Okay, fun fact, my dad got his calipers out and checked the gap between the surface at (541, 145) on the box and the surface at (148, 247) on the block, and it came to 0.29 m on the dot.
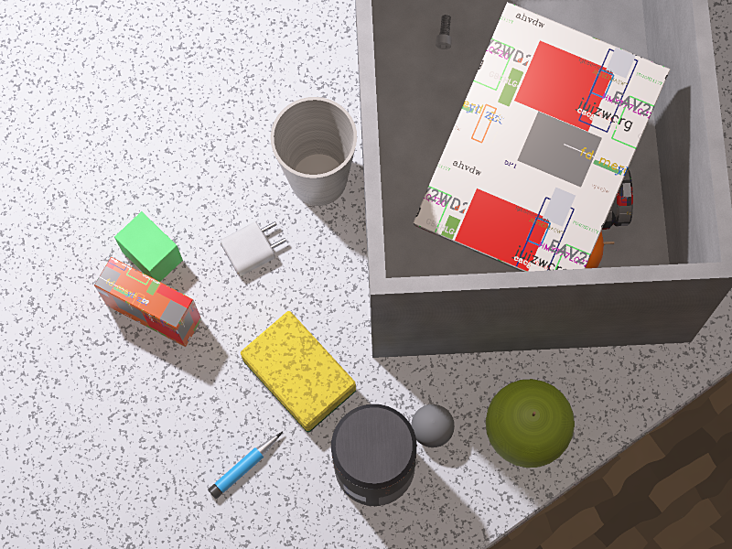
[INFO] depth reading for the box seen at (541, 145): 1.07 m
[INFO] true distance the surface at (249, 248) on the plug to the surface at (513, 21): 0.26 m
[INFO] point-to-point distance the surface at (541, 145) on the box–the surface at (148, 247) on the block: 0.29 m
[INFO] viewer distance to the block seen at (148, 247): 1.16 m
